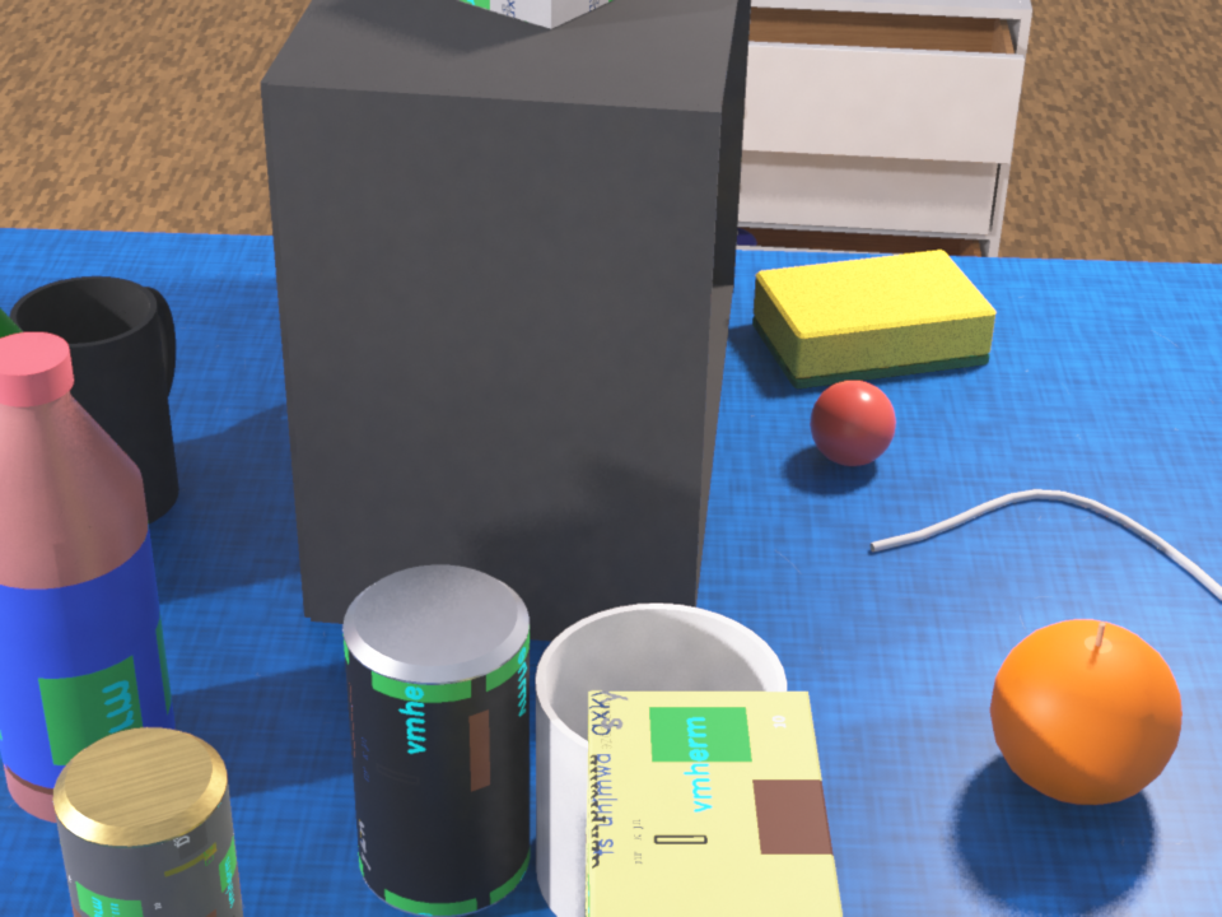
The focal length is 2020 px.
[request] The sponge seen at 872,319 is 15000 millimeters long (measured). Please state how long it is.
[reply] About 127 millimeters, going by the photo. Is 15000 millimeters a typo?
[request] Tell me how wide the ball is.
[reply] 42 millimeters
